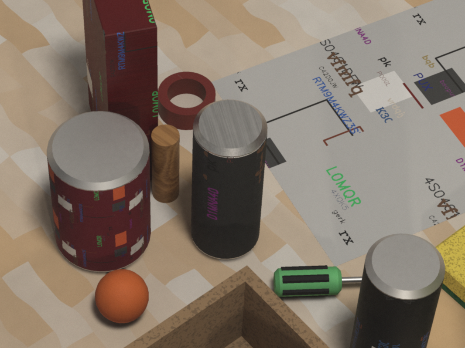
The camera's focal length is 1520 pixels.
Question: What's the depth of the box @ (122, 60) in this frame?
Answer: approx. 1095 millimeters

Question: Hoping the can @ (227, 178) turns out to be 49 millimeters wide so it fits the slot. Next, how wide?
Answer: approx. 52 millimeters

